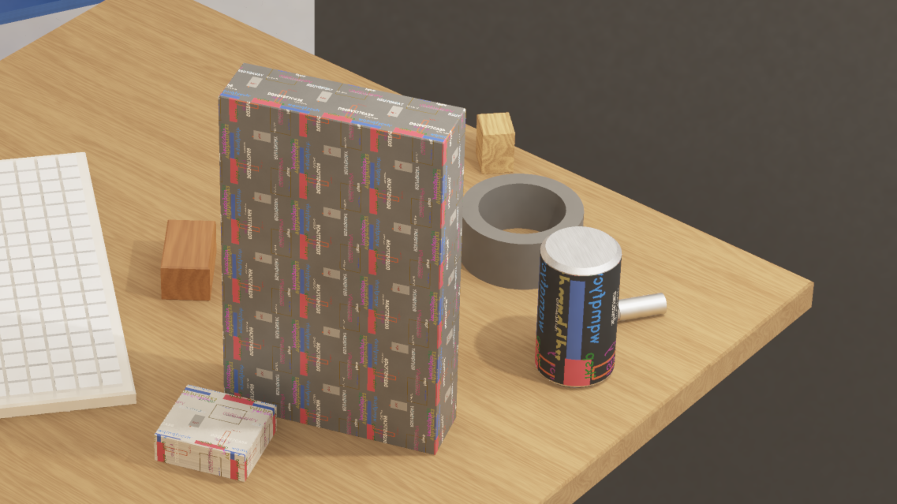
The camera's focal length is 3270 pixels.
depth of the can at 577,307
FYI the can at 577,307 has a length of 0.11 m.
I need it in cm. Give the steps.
True span = 11.0 cm (your figure)
Edge pixels: (574, 387), (582, 227)
Apparent span = sqrt((582 - 574)^2 + (387 - 227)^2) = 160 px
Distance = focal length * true span / apparent span = 3270 * 11.0 / 160 = 224.8 cm
